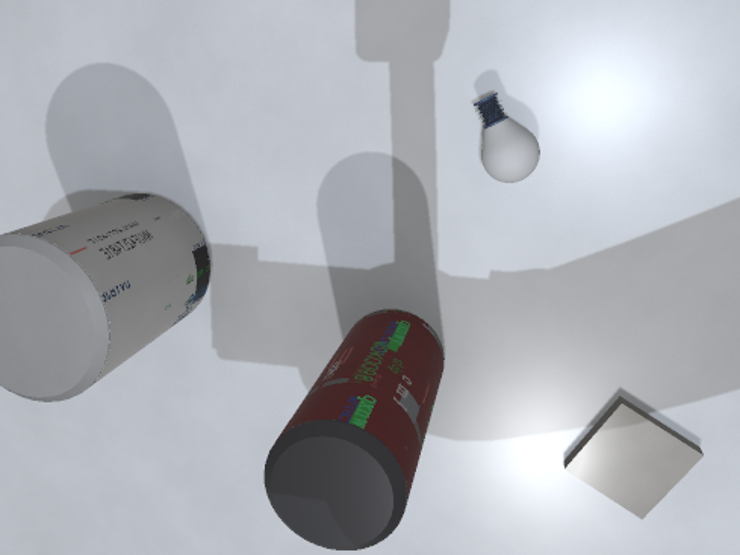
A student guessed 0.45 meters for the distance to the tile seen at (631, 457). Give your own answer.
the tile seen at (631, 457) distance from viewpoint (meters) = 0.36
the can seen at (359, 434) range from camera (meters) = 0.248
